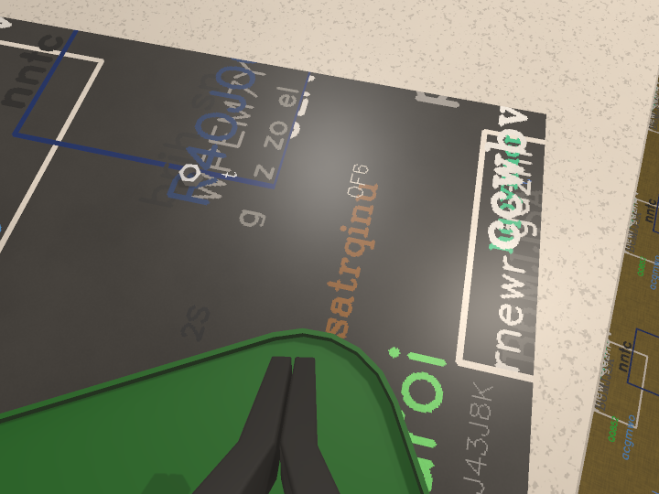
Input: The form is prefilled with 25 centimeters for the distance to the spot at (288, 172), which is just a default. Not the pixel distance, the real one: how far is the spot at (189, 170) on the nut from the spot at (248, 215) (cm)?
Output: Measured in 3D, the distance from the spot at (189, 170) on the nut to the spot at (248, 215) is 3.9 centimeters.
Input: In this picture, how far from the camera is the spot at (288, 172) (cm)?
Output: The camera is separated from the spot at (288, 172) by 22.5 centimeters.
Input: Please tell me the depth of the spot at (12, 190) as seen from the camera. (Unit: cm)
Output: The z-distance from the camera to the spot at (12, 190) is 22.1 centimeters.
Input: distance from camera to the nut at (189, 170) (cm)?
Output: The camera sees the nut at (189, 170) at a depth of 22.3 centimeters.
